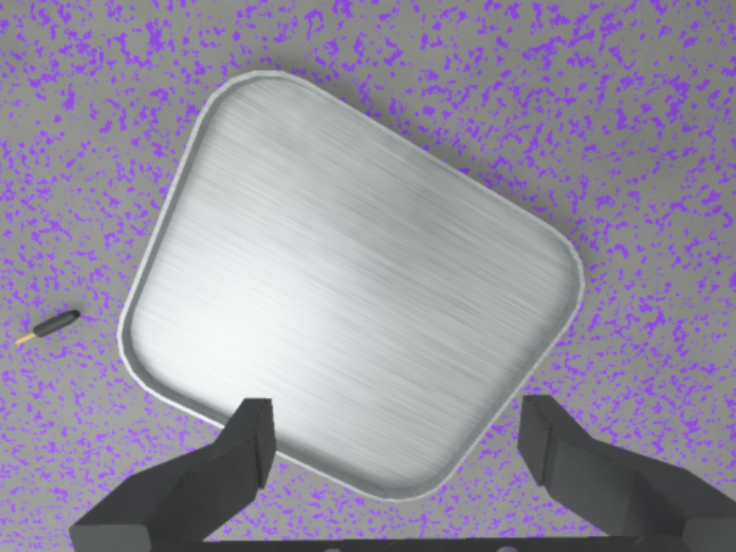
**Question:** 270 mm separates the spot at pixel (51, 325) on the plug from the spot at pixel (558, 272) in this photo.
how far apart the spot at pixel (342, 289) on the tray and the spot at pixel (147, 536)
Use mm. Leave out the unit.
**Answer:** 136

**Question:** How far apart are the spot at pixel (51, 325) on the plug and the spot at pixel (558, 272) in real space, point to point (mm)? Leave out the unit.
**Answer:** 270

